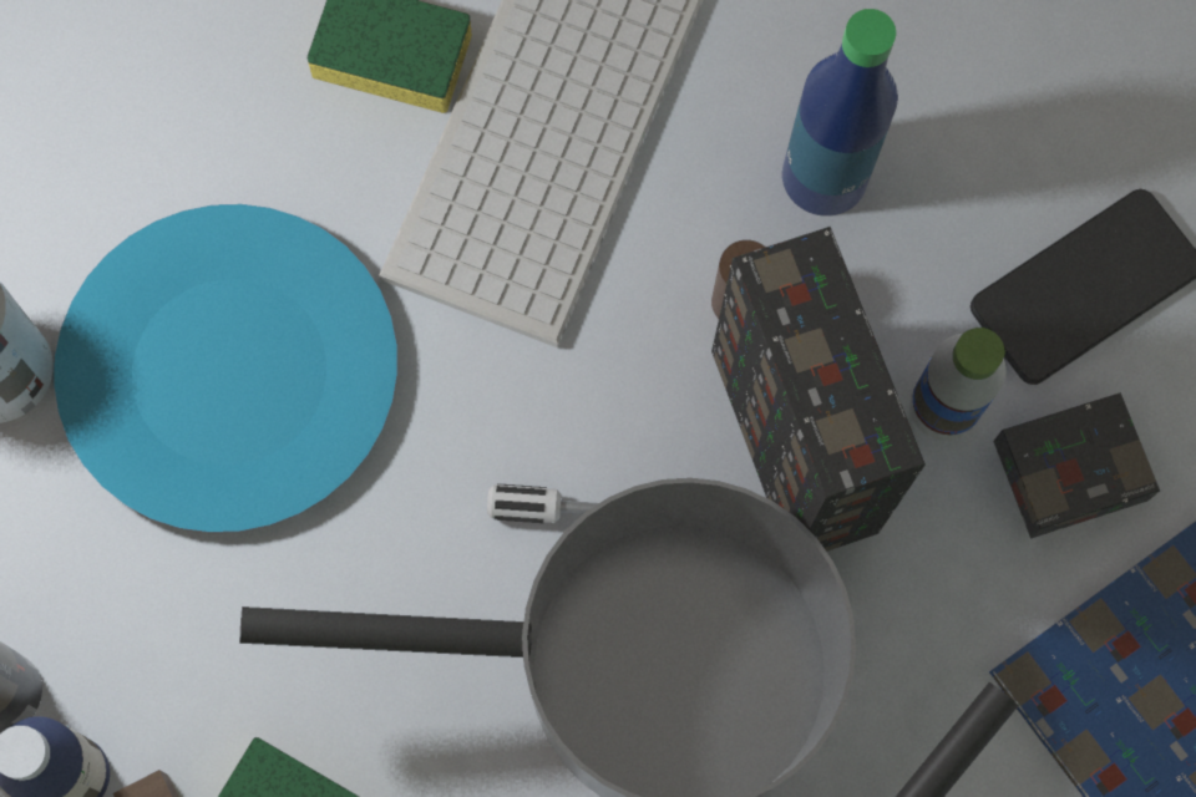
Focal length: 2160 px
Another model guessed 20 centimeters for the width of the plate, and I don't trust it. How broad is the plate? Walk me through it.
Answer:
Depth ≈ 143.4 cm
Edges: (55, 367), (396, 367)
Size in pixels = 396 − 55 = 341 px
Physical size = depth × size in pixels ÷ focal length = 143.4 × 341 ÷ 2160 = 22.6 cm
